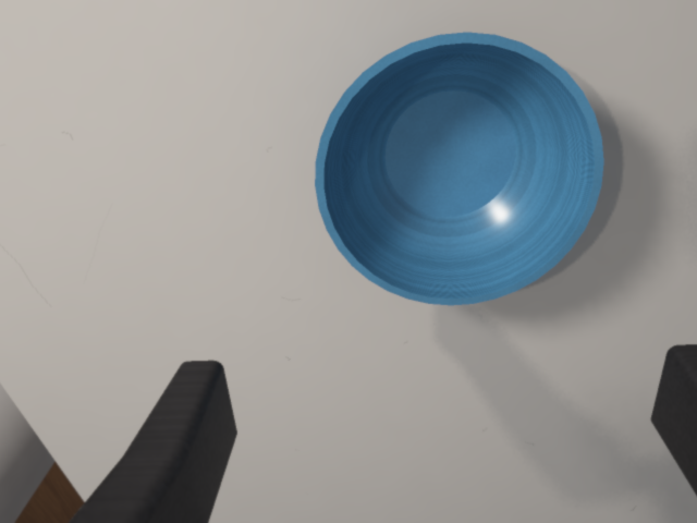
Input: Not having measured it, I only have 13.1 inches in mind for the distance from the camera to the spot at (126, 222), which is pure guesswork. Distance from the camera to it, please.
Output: Around 9.5 inches.
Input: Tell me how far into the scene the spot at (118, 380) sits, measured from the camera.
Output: Around 11.2 inches.
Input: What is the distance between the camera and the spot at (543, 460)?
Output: Around 11.6 inches.
